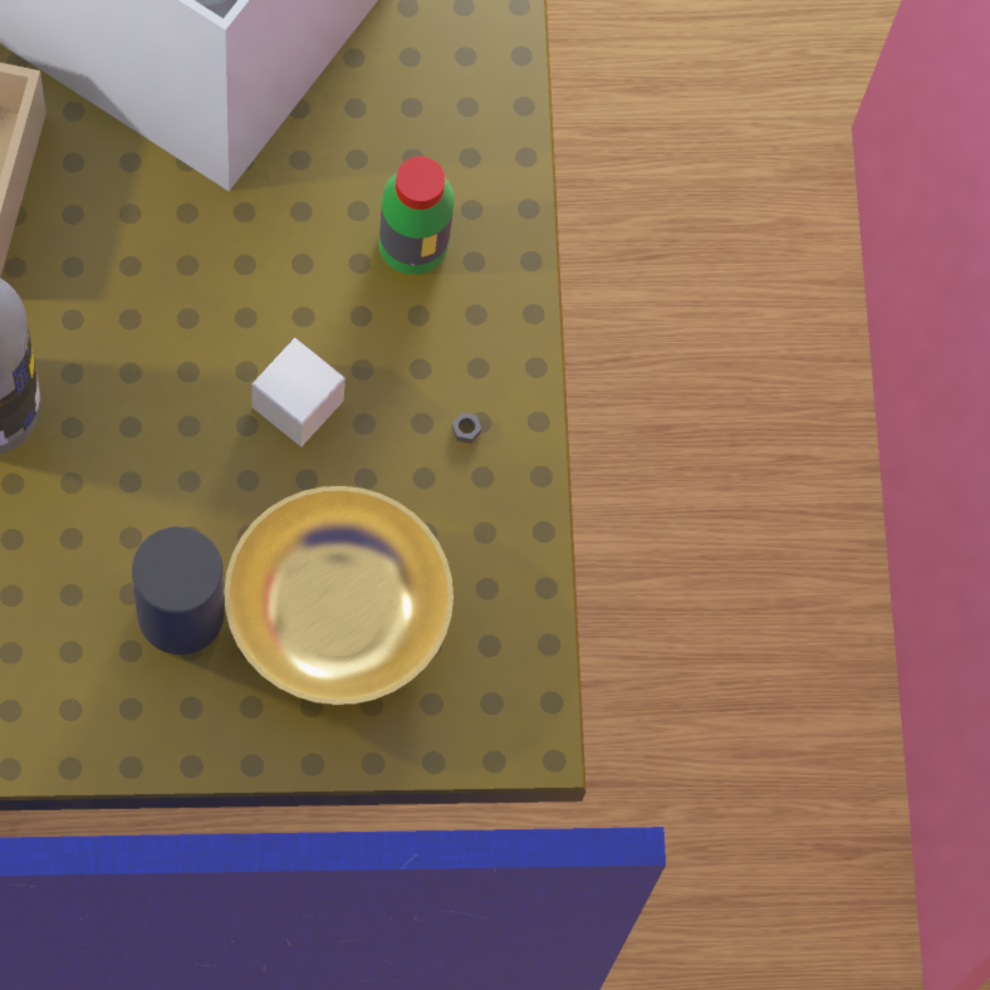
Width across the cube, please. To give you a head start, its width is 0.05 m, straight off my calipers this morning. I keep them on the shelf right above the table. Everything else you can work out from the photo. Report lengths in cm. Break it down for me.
Real size = 5.0 cm (your figure)
There's nothing to calculate: the width is 5.0 cm.
